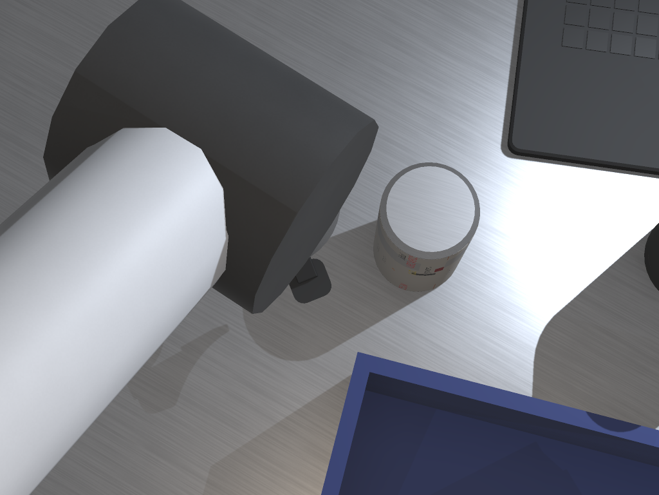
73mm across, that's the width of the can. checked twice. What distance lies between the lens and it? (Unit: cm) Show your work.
Real size ≈ 7.3 cm (as stated)
Opposite edges: (380, 203), (465, 249)
Size in the image = sqrt((465 - 380)^2 + (249 - 203)^2) = 97 px
Focal length ≈ 1080 px
Distance from the camera = focal length * real size / size in the image = 1080 * 7.3 / 97 = 81.3 cm
